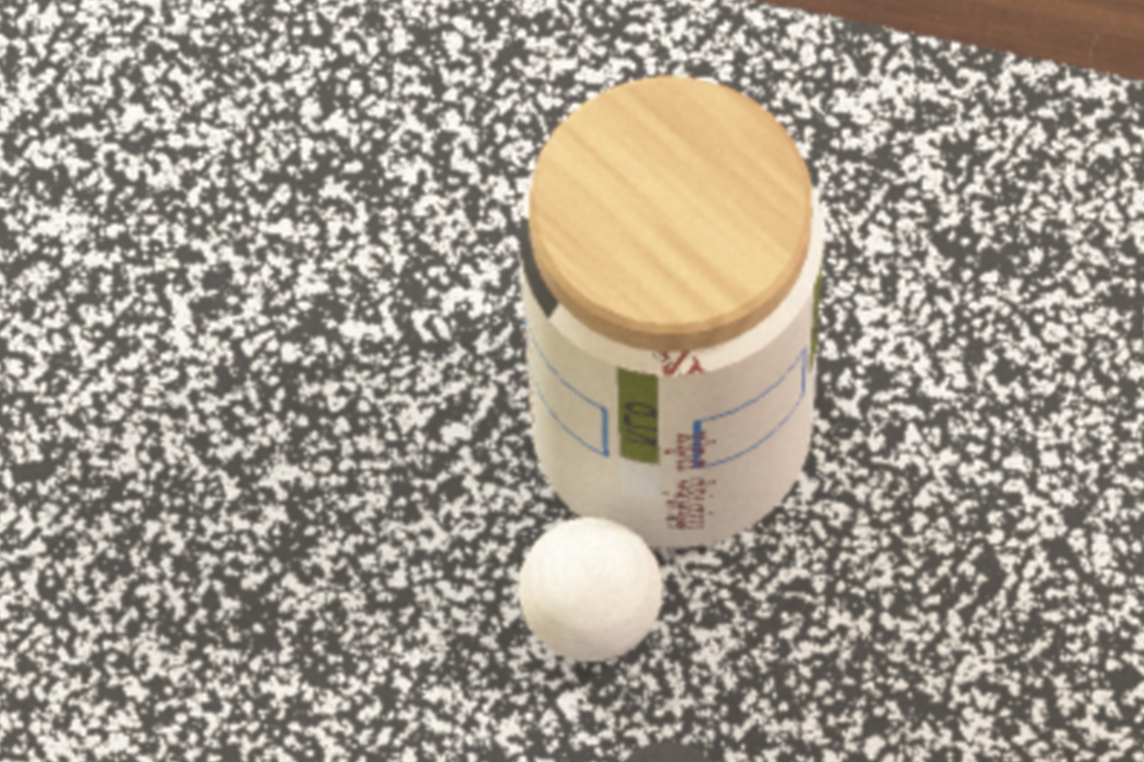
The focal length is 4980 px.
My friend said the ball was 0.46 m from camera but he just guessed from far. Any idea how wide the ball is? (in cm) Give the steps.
Depth ≈ 137.2 cm
Endpoints: (521, 589), (659, 589)
Apparent size = 659 − 521 = 138 px
Actual size = depth × apparent size ÷ focal length = 137.2 × 138 ÷ 4980 = 3.8 cm
